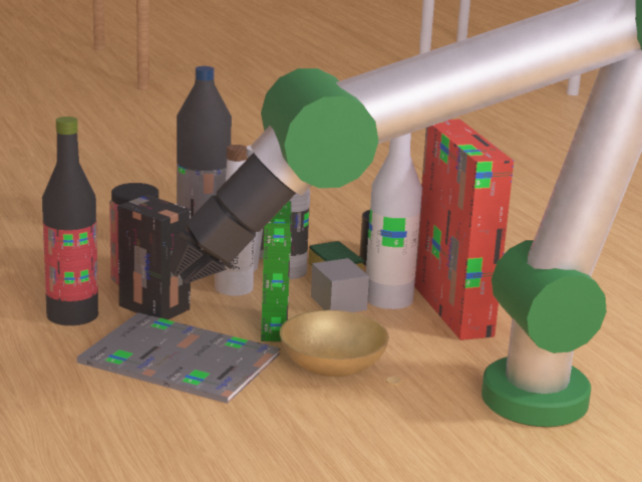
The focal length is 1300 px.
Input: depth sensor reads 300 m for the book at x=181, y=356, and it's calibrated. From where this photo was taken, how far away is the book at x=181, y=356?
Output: 300 m can't be right. It looks like about 1.8 m.
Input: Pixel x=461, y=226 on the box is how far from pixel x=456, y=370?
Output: 0.21 m
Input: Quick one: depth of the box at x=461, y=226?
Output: 1.86 m
